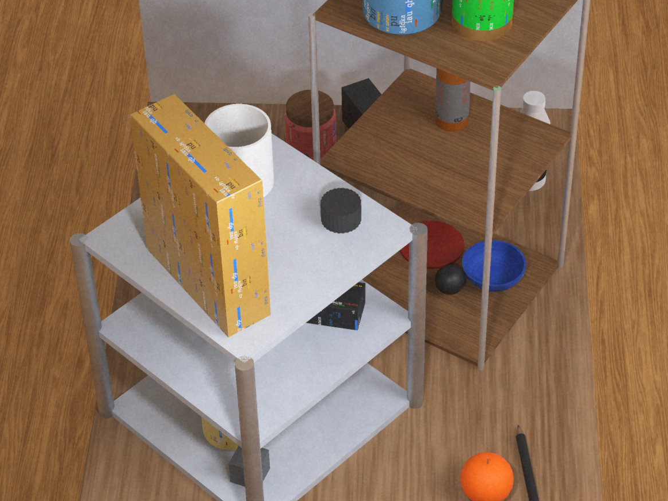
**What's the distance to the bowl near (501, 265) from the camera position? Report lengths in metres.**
Depth: 2.51 m.

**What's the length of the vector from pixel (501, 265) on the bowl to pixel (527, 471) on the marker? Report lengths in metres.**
Around 0.35 m, point to point.

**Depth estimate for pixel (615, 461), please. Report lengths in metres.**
About 3.23 m.

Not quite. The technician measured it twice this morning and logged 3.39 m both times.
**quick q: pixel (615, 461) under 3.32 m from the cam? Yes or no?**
No

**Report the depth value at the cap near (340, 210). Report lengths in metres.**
The depth is 2.23 m.

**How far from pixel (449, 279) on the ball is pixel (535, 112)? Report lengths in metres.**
It comes to 0.28 m.

